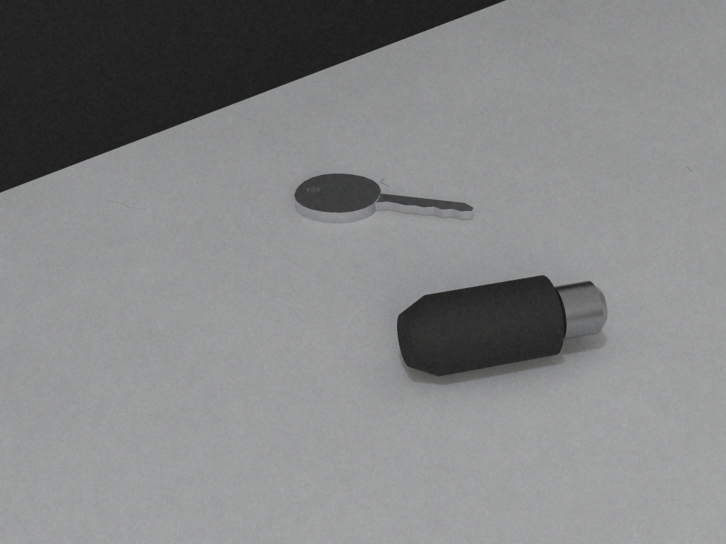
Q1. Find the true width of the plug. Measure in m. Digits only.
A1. 0.02

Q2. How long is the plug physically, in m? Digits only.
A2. 0.053

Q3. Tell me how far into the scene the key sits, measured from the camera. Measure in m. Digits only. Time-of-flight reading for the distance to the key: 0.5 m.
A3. 0.5

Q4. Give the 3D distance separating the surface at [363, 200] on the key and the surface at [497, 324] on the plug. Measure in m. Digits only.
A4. 0.099

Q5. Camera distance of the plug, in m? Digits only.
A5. 0.415

